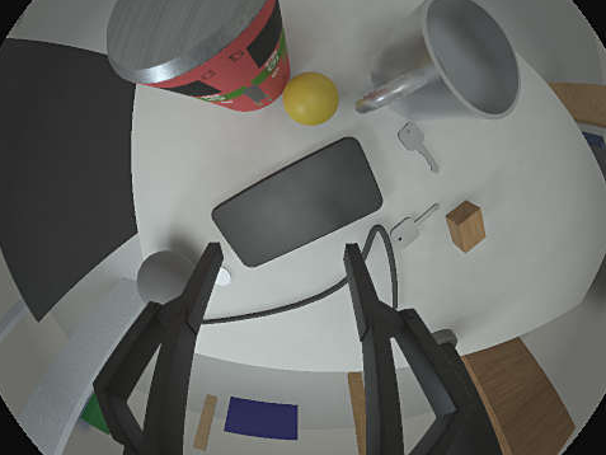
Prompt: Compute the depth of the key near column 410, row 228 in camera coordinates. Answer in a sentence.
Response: That's 192 millimeters.

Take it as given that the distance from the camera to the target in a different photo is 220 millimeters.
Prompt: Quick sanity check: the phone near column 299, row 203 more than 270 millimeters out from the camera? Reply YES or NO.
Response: NO.

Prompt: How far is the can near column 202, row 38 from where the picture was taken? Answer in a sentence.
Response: The depth is 38 millimeters.

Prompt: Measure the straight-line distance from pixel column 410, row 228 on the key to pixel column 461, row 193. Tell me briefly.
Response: ~70 millimeters

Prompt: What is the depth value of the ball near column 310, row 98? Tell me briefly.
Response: Close to 116 millimeters.

